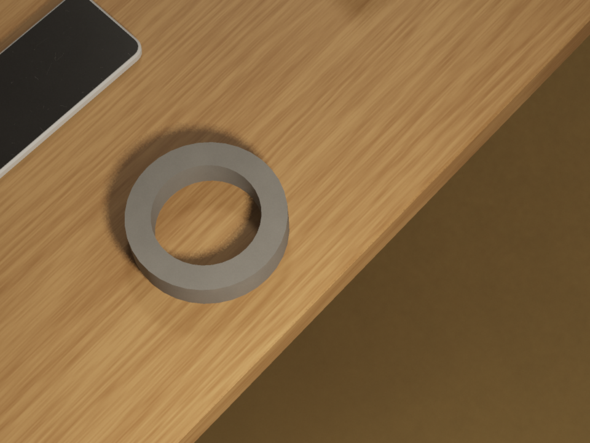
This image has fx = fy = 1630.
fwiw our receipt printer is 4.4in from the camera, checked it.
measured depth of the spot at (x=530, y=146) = 84.6in
